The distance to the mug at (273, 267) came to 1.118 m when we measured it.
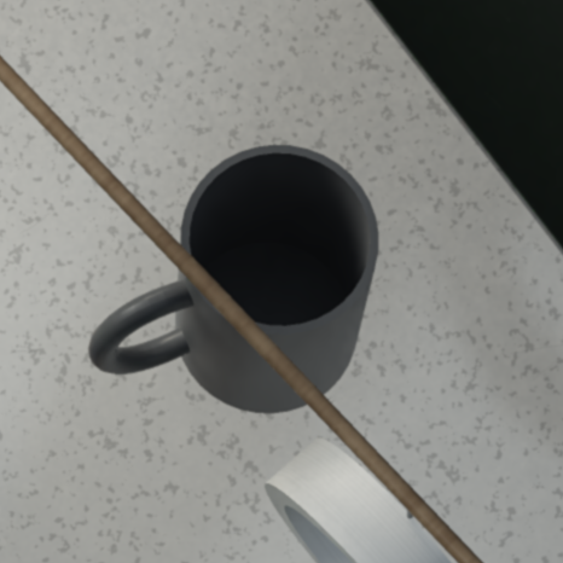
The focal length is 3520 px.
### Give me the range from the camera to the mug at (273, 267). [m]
1.118 m.

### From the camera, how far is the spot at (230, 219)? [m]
1.086 m.

